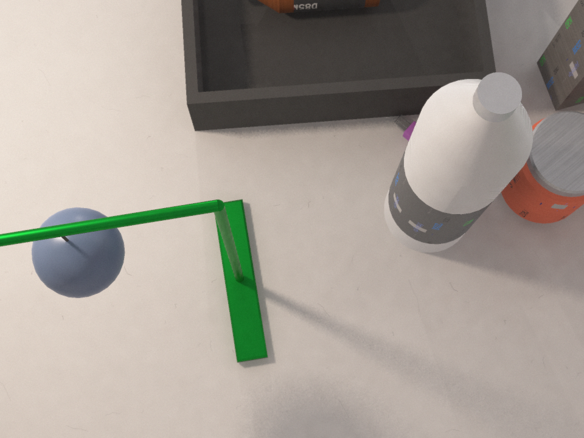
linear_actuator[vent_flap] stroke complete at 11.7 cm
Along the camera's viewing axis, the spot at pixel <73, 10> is 93.6 cm out.
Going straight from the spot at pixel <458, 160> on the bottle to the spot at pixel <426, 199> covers 8.6 cm.
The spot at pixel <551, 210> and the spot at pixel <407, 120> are 17.3 cm apart.
